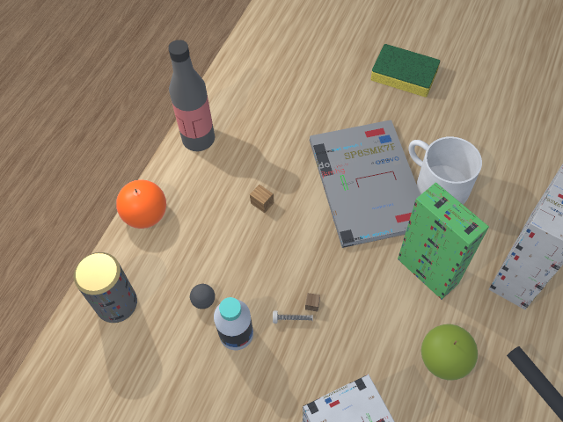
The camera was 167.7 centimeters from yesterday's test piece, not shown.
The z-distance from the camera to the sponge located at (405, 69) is 121.4 centimeters.
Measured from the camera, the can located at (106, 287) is 91.1 centimeters away.
